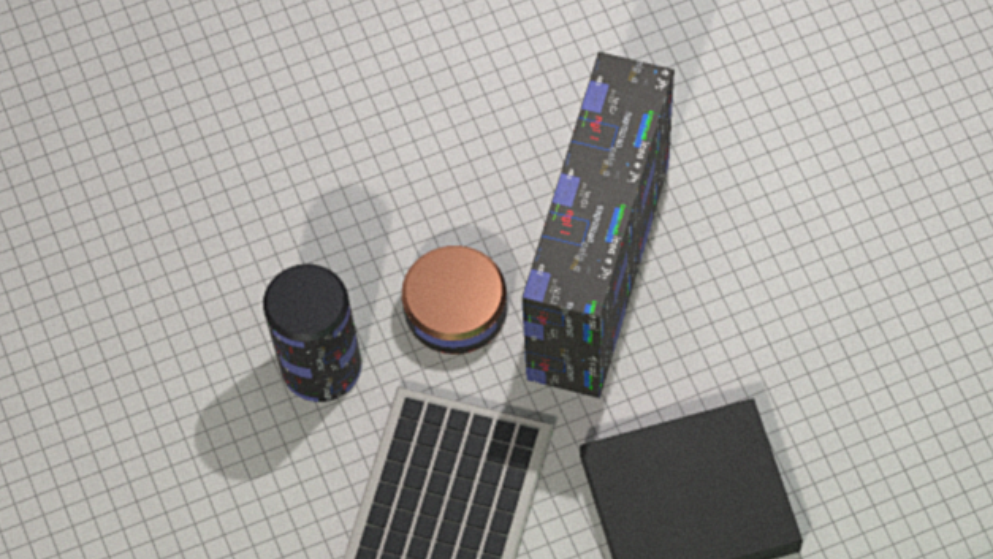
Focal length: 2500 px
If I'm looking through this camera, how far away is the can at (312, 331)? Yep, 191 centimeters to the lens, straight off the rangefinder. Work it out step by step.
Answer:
Depth = 191.0 cm (your figure)
There's nothing to calculate: the depth is 191.0 cm.
